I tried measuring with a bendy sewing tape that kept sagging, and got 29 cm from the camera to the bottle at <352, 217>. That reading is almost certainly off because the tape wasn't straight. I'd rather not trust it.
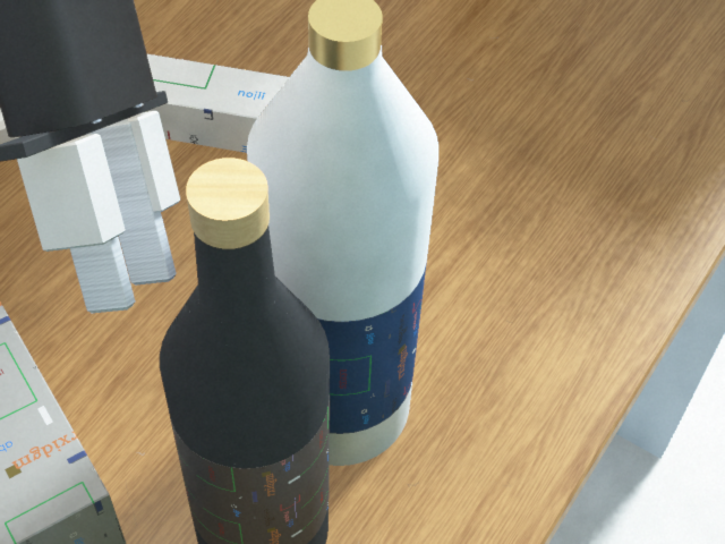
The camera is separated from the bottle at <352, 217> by 50.8 cm.
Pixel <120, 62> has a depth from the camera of 48.4 cm.
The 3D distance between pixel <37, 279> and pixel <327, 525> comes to 26.4 cm.
